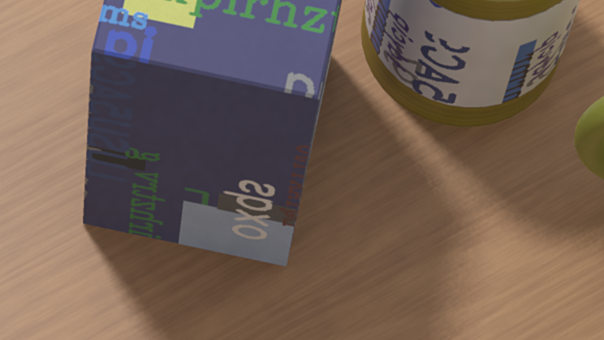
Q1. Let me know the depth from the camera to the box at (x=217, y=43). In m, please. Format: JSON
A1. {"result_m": 0.928}

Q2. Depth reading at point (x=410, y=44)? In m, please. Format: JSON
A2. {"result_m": 1.022}

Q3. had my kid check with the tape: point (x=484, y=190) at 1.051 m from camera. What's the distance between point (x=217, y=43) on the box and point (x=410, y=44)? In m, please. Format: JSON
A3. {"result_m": 0.108}

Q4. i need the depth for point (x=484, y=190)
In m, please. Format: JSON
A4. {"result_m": 1.051}

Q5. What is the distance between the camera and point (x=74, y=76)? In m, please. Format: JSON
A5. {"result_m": 1.055}

